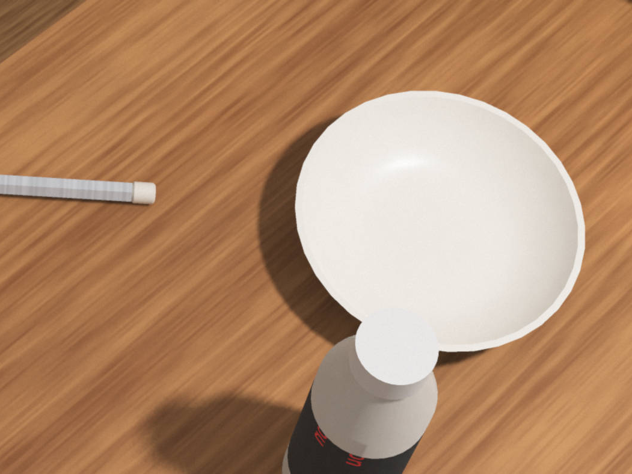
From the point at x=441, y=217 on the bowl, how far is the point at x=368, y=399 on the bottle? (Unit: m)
0.175
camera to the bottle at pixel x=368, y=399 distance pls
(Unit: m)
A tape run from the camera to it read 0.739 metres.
0.739
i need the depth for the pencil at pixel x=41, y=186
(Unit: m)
0.869
